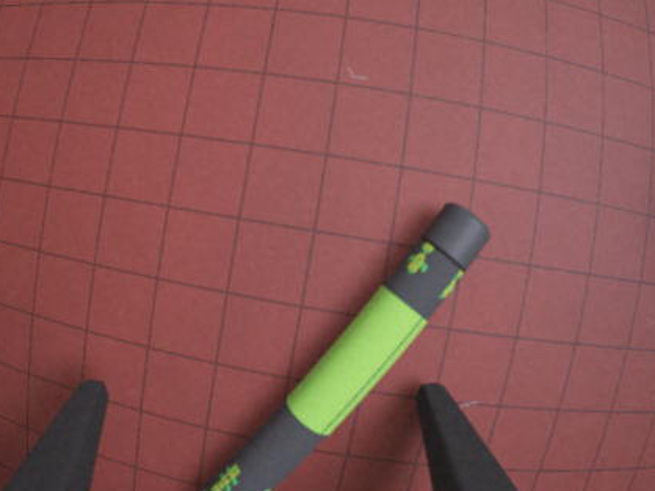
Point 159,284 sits 11.8 cm from the camera.
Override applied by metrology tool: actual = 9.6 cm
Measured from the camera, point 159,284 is 9.6 cm away.
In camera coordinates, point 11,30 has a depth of 9.4 cm.
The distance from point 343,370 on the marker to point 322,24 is 7.1 cm.
